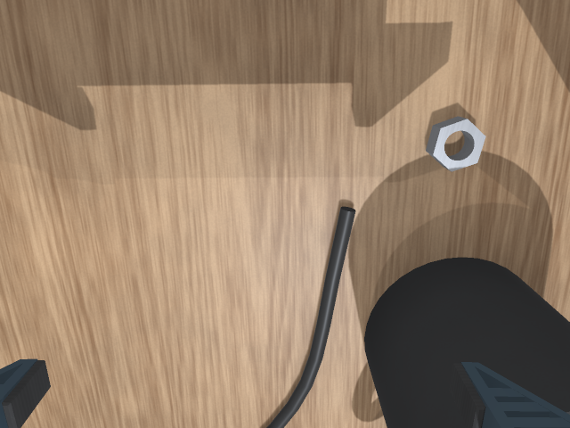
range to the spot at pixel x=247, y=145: 19 centimetres
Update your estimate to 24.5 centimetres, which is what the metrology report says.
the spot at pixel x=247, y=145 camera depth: 24.5 centimetres
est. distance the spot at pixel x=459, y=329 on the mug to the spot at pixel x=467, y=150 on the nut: 9.7 centimetres
